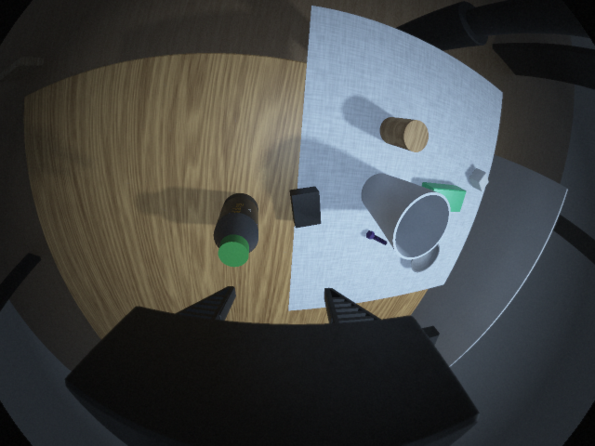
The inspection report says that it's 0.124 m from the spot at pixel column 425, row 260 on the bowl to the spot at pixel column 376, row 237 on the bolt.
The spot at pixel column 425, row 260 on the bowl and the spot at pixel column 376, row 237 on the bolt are 0.124 m apart.
